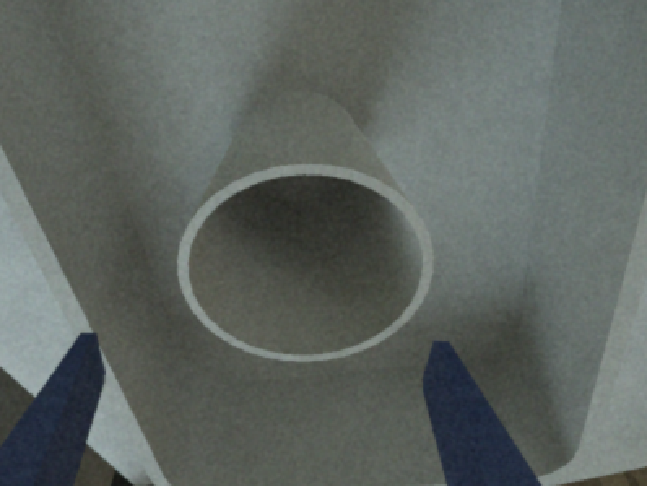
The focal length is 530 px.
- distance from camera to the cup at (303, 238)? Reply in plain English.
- 21.1 centimeters, roughly.
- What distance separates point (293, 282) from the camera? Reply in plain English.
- Close to 19.5 centimeters.
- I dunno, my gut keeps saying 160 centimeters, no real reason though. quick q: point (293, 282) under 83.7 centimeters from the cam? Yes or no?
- Yes.
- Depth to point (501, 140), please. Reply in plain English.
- 22.2 centimeters, roughly.
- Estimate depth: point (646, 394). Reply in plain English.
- I'd say 33 centimeters.
